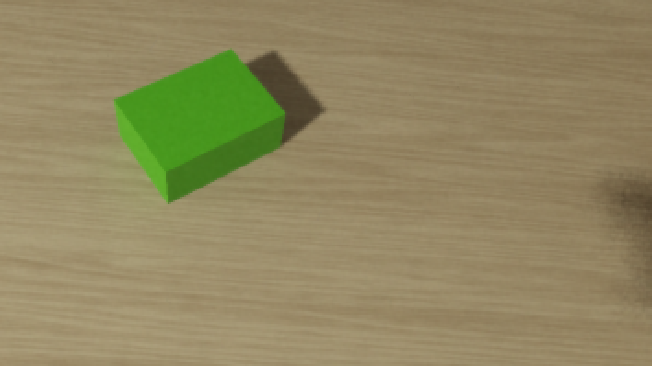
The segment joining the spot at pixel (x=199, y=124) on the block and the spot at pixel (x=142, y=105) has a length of 1in.
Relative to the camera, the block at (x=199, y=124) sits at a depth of 13in.
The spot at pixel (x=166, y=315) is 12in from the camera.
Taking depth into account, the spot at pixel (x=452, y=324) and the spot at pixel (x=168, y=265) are 5in apart.
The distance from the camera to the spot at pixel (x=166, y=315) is 12in.
